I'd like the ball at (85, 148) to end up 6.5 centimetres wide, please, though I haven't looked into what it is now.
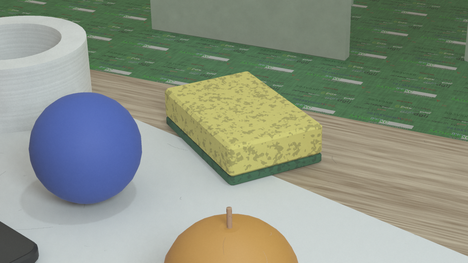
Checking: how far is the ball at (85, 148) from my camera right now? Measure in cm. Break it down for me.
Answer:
Real size ≈ 6.5 cm
Endpoints: (28, 148), (141, 148)
Size in the image = 141 - 28 = 113 px
Focal length ≈ 910 px
Depth = focal length * real size / size in the image = 910 * 6.5 / 113 = 52.3 cm
